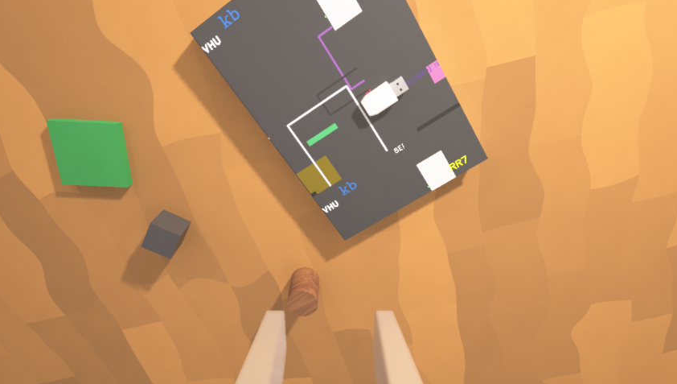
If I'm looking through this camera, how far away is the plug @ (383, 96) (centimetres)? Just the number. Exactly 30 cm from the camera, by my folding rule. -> 30
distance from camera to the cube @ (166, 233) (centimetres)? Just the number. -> 34.5
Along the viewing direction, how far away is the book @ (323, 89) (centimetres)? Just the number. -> 30.6
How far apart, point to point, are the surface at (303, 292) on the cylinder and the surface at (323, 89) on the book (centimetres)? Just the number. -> 19.2
